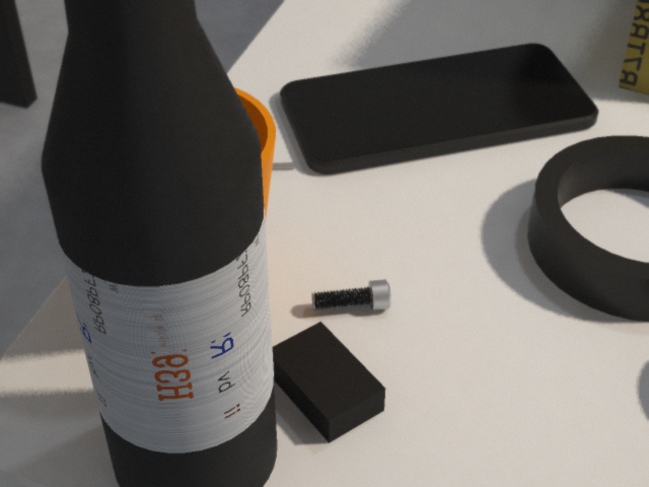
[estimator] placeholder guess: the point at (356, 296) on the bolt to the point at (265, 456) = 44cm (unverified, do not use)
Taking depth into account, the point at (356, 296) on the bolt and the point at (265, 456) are 9cm apart.
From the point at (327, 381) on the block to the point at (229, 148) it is 14.1cm.
